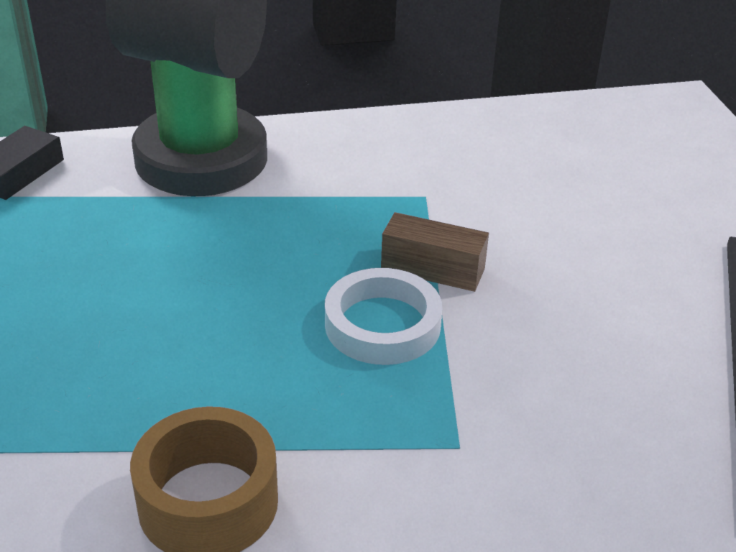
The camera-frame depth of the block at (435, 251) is 947 mm.
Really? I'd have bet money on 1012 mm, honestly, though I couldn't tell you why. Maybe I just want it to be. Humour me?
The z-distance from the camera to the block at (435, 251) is 947 mm.
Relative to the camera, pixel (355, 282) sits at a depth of 928 mm.
